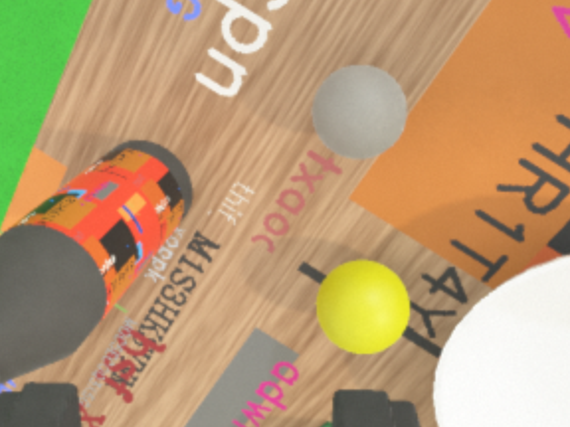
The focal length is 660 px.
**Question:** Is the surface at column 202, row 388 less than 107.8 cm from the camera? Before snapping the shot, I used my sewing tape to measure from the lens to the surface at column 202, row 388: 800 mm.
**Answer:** Yep.

